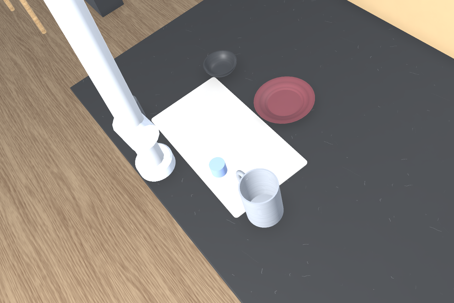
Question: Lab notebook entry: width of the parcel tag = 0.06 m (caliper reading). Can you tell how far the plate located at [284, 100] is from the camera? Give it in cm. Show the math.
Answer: Physical size ≈ 14.5 cm
Endpoints: (254, 100), (314, 100)
Size in pixels = 314 - 254 = 60 px
Focal length ≈ 440 px
Distance = focal length × physical size / size in pixels = 440 × 14.5 / 60 = 106.3 cm
